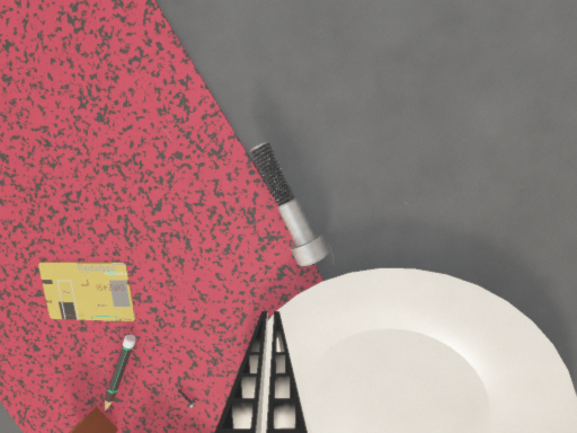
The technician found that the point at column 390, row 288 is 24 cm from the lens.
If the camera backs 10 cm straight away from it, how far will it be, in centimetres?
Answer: 34 cm
